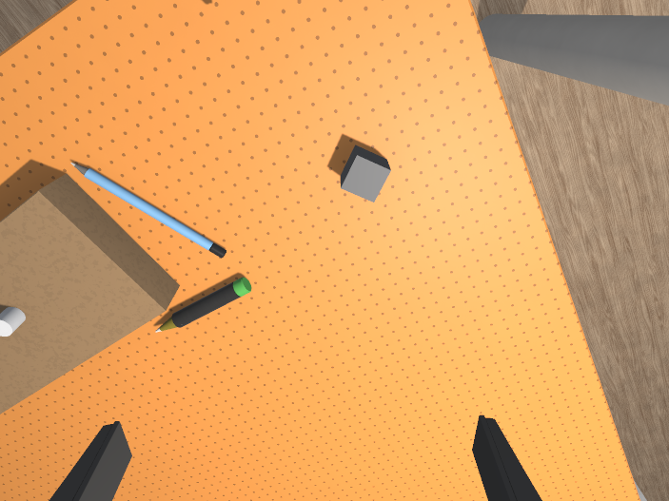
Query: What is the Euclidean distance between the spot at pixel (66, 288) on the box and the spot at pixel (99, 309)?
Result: 31 mm.
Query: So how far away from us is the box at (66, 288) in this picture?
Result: 364 mm.
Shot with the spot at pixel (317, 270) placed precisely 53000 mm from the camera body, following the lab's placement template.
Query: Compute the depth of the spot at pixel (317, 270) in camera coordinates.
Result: 53000 mm can't be right. It looks like about 405 mm.
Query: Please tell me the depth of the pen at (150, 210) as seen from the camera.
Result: 367 mm.
